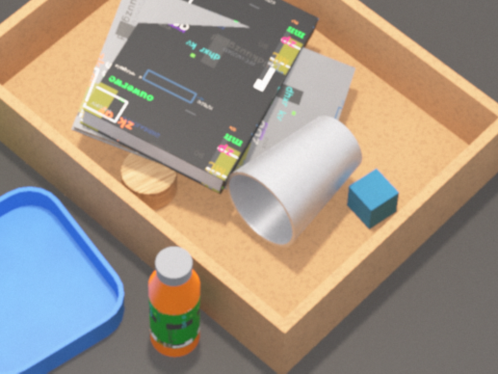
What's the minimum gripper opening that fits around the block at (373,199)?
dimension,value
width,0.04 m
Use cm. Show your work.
Physical span ~ 4.0 cm (your figure)
Answer: 4.0 cm
